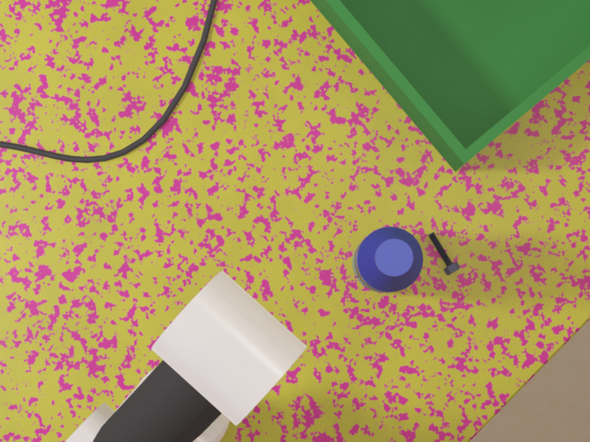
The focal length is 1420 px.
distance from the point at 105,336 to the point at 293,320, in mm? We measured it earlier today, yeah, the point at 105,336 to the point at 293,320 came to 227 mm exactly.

227

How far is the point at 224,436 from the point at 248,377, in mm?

573

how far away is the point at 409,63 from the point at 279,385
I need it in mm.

422

